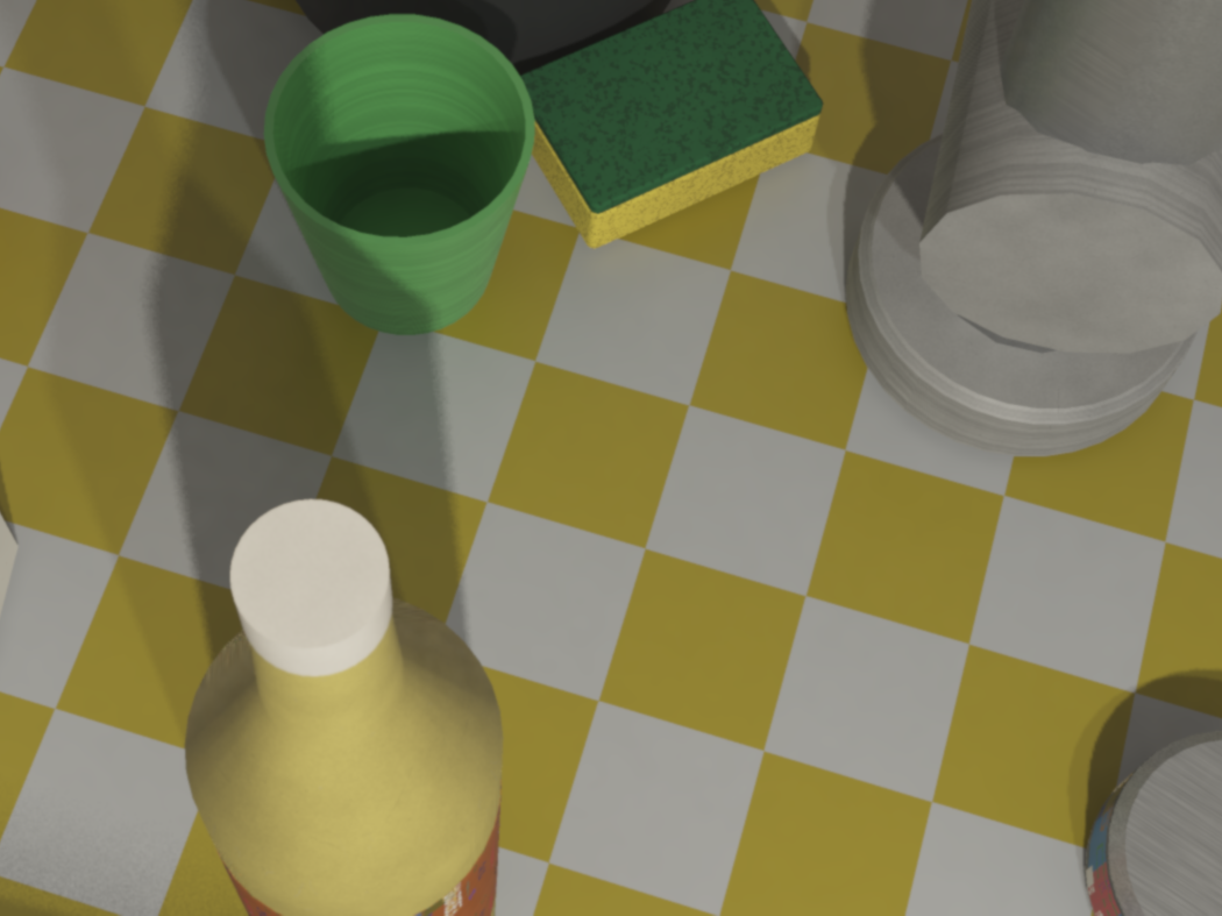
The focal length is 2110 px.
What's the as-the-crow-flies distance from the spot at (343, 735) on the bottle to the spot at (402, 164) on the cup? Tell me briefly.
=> Estimated: 14.1 inches.
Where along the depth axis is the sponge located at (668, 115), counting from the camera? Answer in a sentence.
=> That's 29.8 inches.
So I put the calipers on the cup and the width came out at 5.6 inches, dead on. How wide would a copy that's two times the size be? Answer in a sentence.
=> Going by the figure you gave, it's 11.2 inches.
